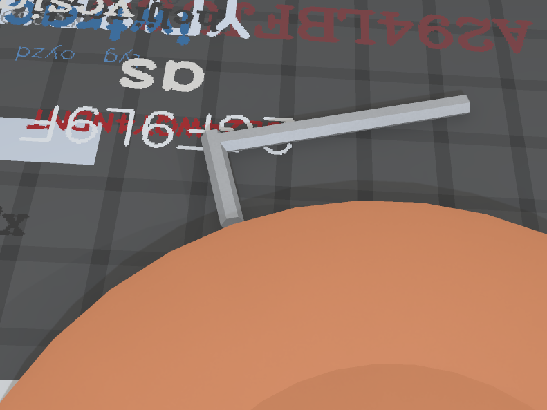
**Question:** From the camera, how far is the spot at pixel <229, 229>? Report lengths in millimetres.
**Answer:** 230 millimeters, roughly.

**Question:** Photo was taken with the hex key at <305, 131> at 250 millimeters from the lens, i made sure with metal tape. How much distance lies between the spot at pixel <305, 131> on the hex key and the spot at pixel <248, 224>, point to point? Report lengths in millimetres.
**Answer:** I get 43 millimeters.

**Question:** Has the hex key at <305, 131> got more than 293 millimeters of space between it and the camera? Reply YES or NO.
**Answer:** NO

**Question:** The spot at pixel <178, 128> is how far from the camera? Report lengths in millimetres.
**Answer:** Depth: 256 millimeters.

